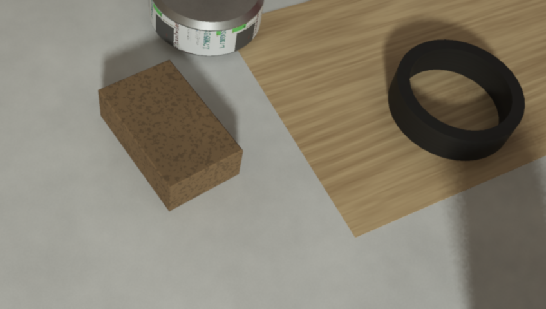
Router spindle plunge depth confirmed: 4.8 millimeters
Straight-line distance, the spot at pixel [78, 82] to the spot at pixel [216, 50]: 100 millimeters.
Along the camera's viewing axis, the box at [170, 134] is 428 millimeters out.
